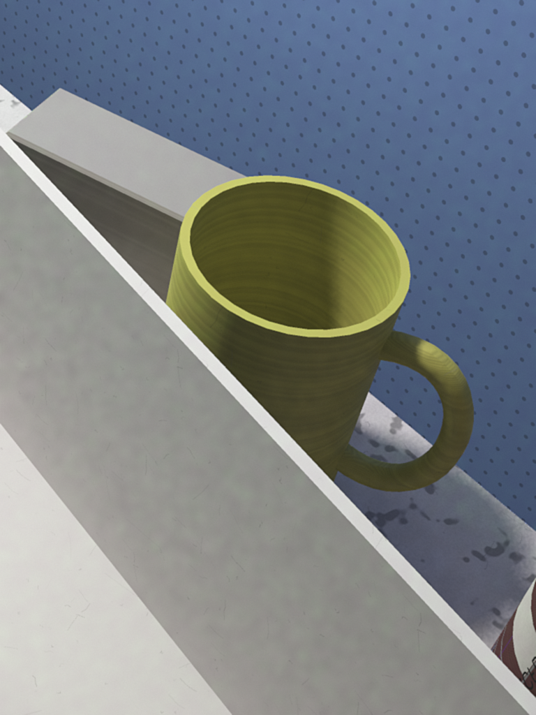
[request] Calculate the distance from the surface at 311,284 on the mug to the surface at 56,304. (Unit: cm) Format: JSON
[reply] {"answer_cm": 10.2}
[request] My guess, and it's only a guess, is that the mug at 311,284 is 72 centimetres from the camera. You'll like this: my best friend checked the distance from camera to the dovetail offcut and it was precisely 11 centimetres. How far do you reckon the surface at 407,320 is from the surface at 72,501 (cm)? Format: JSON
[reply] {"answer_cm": 27.5}
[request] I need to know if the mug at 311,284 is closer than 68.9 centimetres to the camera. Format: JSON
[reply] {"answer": true}
